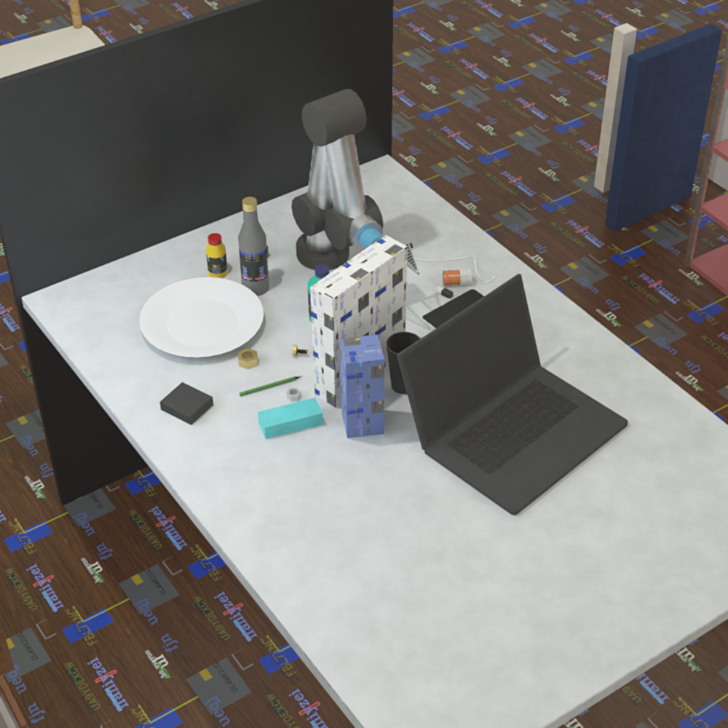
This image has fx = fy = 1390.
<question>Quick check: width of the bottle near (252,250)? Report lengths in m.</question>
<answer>0.06 m</answer>
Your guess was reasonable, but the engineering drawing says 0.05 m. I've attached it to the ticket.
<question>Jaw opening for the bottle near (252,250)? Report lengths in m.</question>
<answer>0.05 m</answer>
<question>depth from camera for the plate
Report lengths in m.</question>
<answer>2.53 m</answer>
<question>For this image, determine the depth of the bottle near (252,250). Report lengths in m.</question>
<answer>2.51 m</answer>
